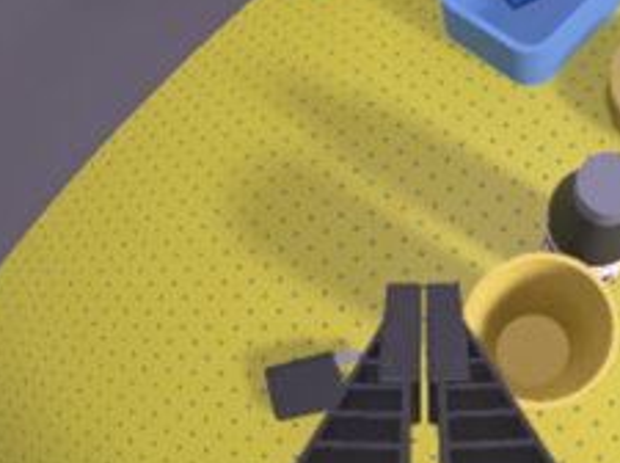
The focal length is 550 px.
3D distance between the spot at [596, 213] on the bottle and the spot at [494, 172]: 14.5 centimetres.
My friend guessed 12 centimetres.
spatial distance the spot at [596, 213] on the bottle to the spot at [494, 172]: 14.5 centimetres.
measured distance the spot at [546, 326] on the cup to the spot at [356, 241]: 13.5 centimetres.
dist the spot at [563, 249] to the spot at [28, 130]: 200.5 centimetres.
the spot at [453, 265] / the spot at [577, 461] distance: 14.5 centimetres.
